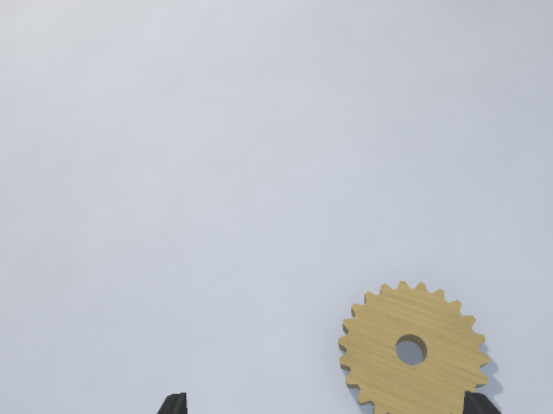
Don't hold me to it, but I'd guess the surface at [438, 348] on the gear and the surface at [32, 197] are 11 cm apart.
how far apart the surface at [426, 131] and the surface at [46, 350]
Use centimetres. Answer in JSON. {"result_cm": 22.6}
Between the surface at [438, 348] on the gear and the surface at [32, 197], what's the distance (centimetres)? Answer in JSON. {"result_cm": 23.9}
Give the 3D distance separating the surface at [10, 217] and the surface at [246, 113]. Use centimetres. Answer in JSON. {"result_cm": 15.4}
